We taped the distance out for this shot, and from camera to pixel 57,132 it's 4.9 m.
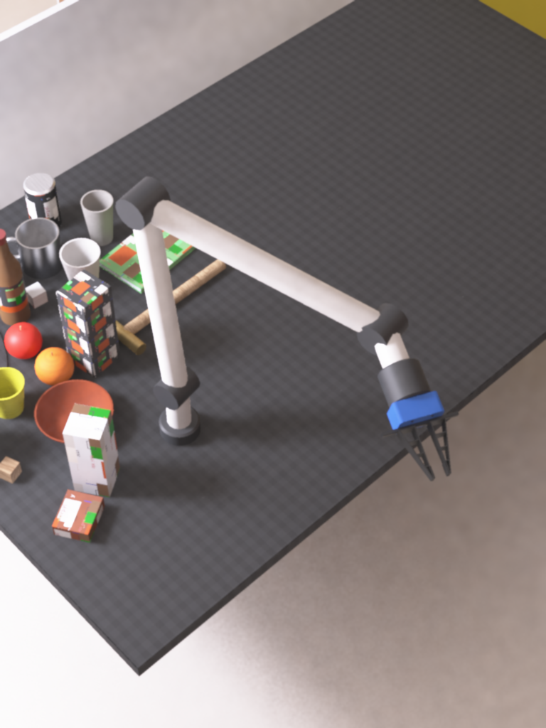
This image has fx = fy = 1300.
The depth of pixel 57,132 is 4.9 m.
